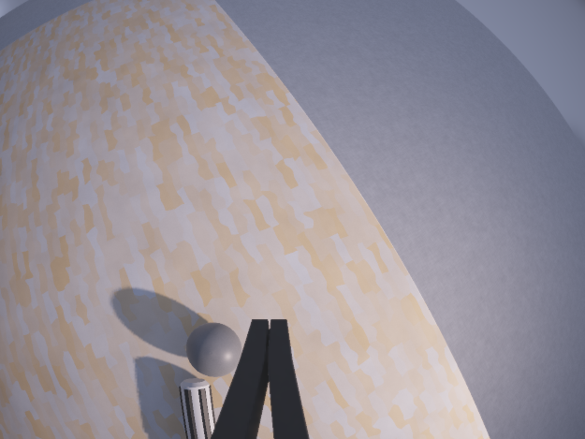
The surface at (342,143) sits 1430 millimetres from the camera.
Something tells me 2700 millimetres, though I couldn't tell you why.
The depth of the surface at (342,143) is 1430 millimetres.
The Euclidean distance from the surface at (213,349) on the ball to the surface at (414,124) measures 1777 millimetres.
